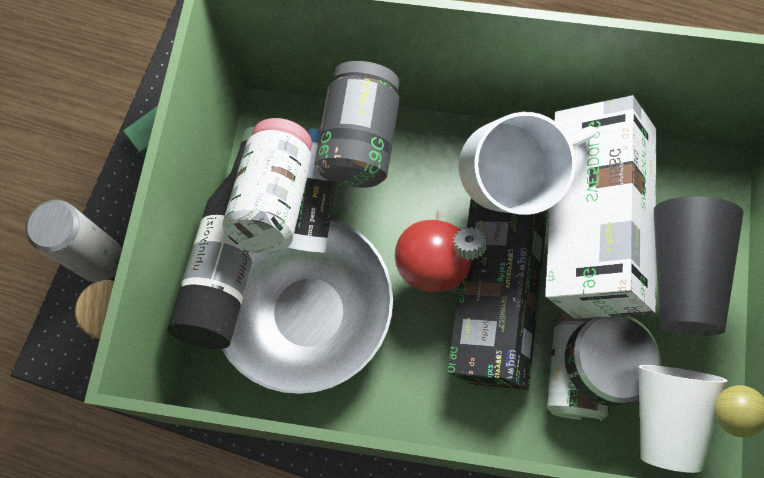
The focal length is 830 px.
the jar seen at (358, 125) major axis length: 12 cm
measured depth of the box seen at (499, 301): 82 cm
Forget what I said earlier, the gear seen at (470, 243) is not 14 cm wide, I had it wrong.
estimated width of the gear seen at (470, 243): 3 cm
